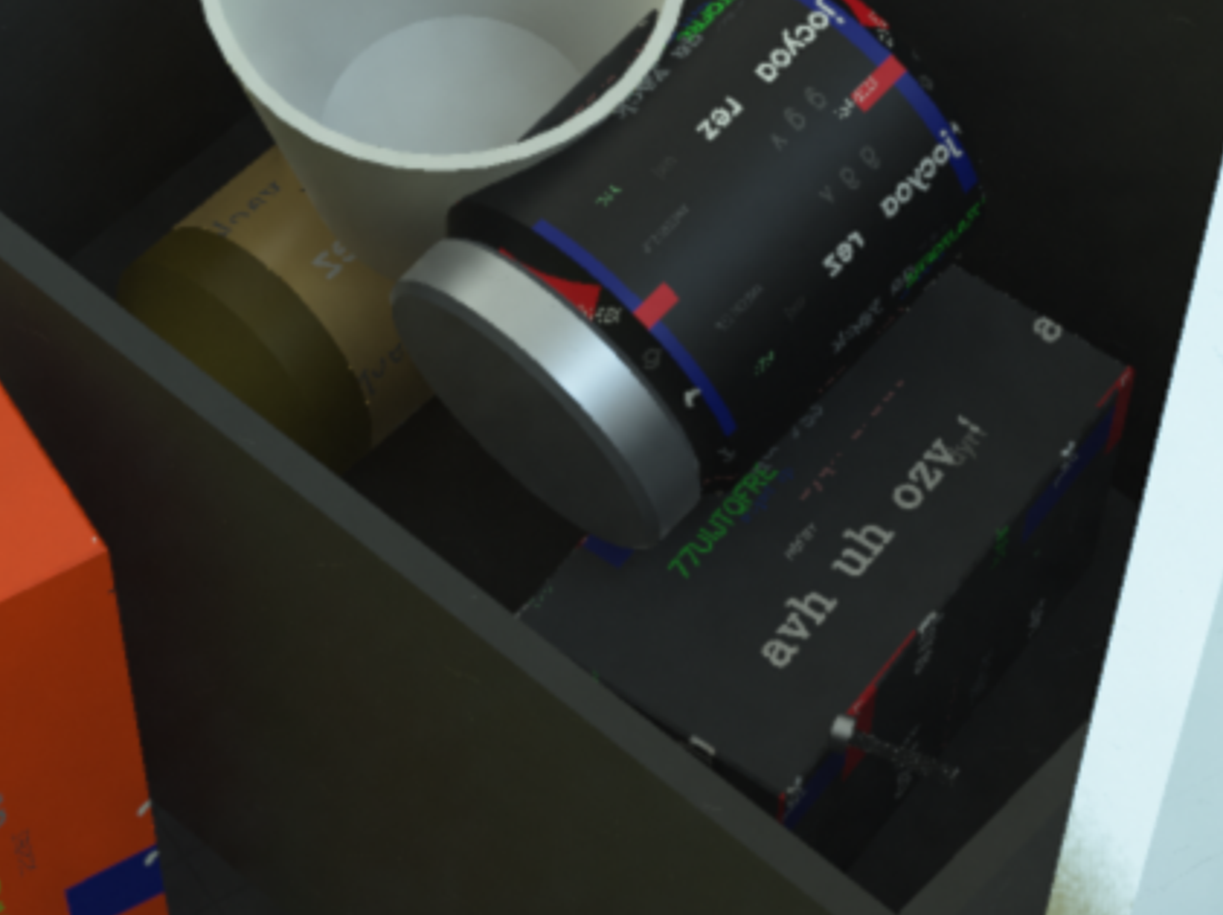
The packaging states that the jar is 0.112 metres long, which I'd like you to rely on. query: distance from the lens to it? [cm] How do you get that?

True size ≈ 11.2 cm (your figure)
Edge pixels: (488, 450), (899, 40)
Size in pixels = sqrt((899 - 488)^2 + (450 - 40)^2) = 581 px
Focal length ≈ 4060 px
Depth = focal length * true size / size in pixels = 4060 * 11.2 / 581 = 78.3 cm
